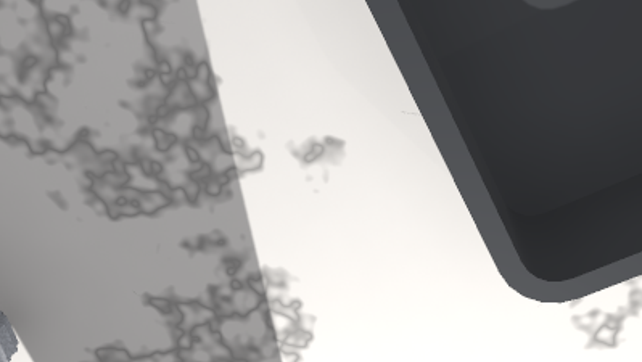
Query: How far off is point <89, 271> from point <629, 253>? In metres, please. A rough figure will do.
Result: About 0.2 m.
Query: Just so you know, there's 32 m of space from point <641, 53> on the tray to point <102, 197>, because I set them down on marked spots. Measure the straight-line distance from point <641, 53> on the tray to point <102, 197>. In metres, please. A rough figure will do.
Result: It looks closer to 0.2 m, so I'd double-check that 32 m.
